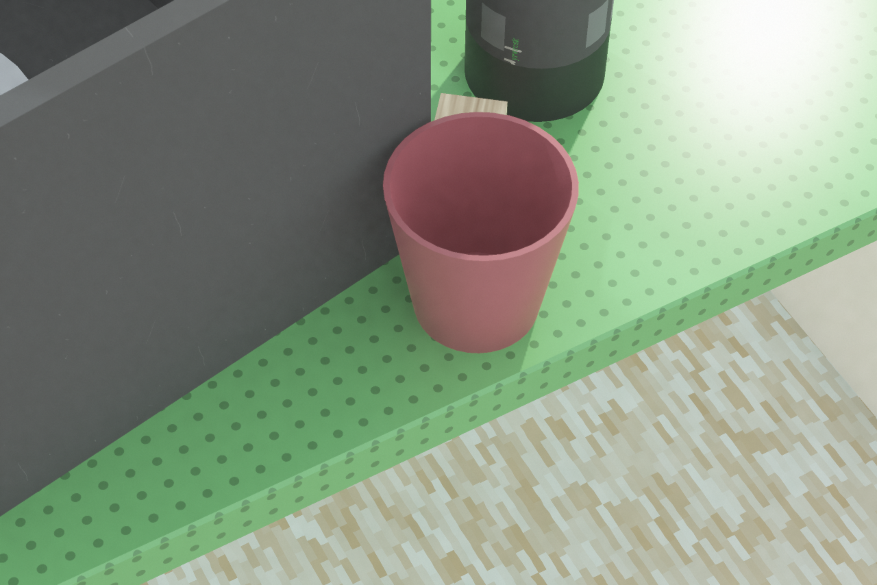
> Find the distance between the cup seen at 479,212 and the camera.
Maybe 838mm.
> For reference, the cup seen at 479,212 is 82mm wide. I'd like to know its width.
82mm, going by the figure you gave.
